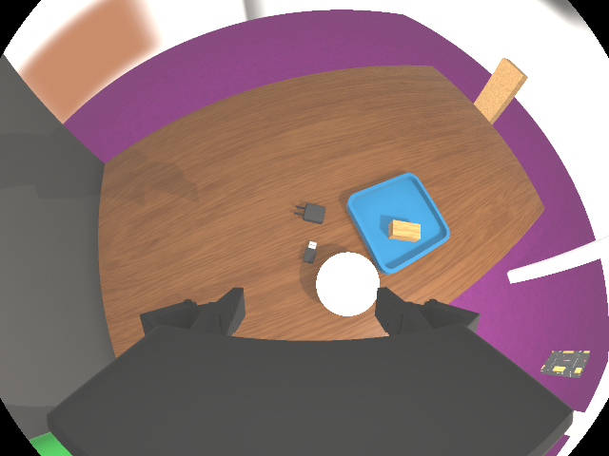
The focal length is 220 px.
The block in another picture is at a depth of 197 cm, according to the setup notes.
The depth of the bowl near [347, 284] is 35 cm.
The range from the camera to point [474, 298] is 109 cm.
